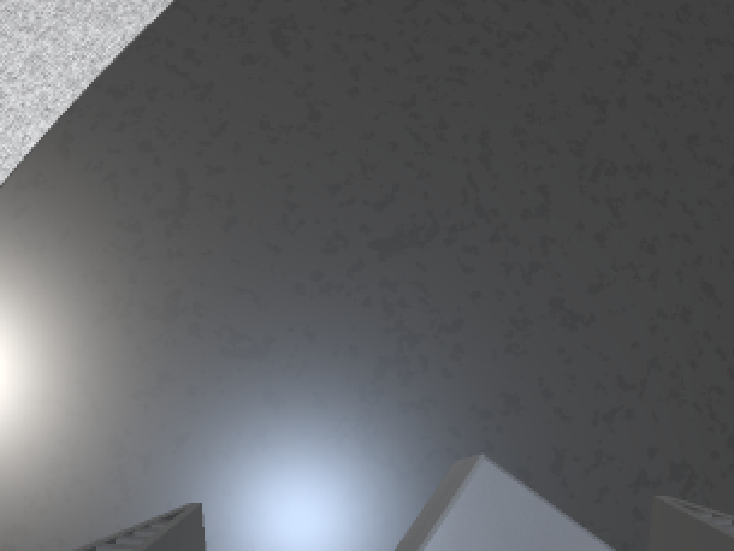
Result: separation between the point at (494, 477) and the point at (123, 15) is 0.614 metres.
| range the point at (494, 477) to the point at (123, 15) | 0.614 metres |
